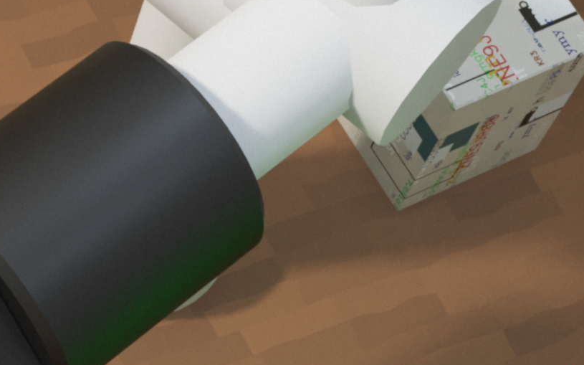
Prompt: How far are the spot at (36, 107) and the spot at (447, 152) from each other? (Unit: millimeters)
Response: Around 269 millimetres

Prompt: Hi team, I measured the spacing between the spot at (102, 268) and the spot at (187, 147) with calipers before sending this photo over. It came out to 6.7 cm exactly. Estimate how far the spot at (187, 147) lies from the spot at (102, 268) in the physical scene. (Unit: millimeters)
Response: 67 millimetres

